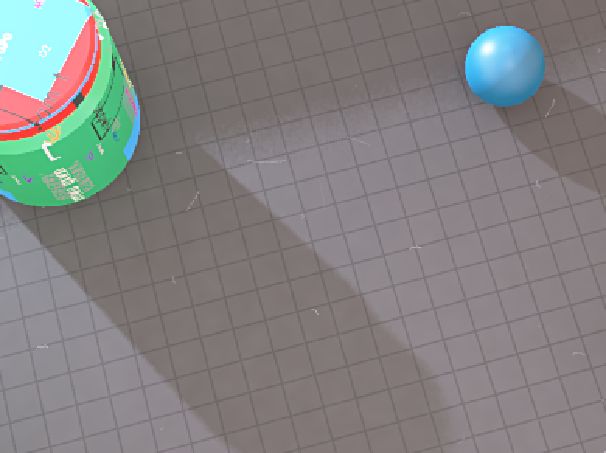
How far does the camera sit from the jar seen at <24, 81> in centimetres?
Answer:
48.7cm
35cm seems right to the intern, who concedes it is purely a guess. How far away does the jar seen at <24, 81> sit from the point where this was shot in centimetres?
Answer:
48.7cm
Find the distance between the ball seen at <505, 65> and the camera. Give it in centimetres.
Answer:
54.8cm
